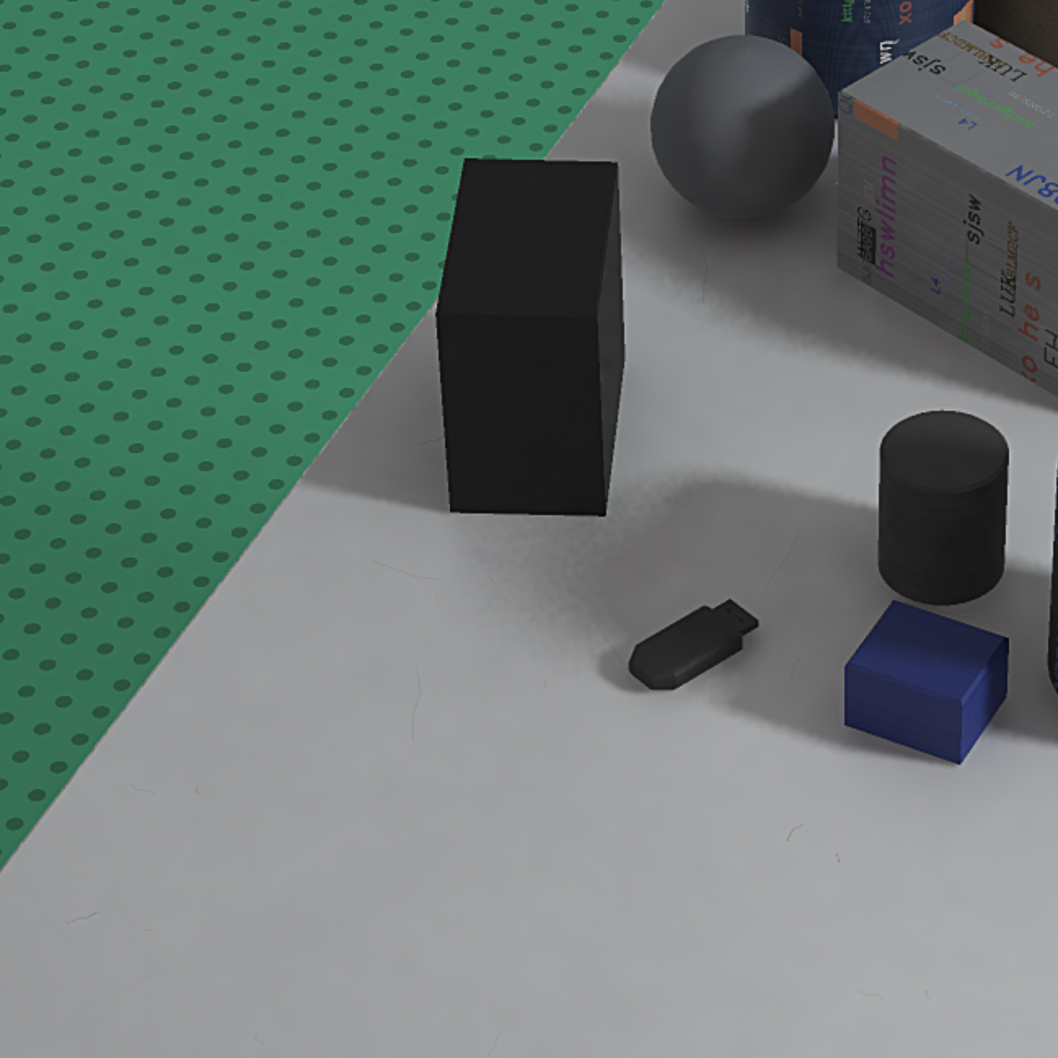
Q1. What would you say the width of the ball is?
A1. Probably around 0.07 metres.

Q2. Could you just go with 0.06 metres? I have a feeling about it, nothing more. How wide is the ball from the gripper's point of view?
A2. Roughly 0.07 metres.

